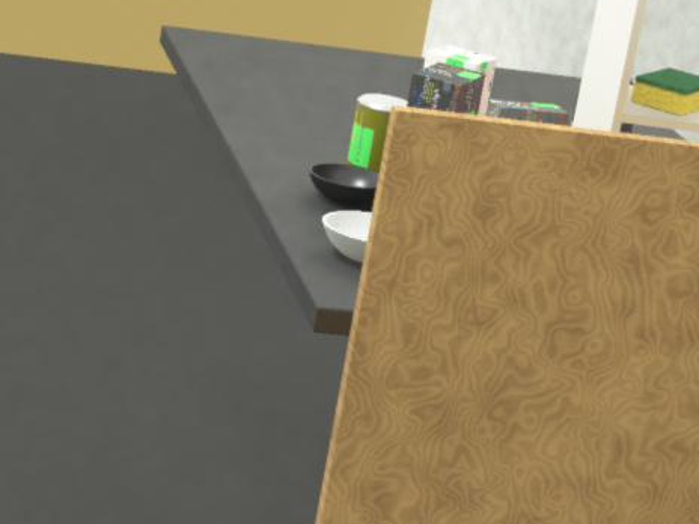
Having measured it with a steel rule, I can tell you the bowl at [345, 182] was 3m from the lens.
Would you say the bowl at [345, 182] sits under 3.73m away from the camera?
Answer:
Yes.
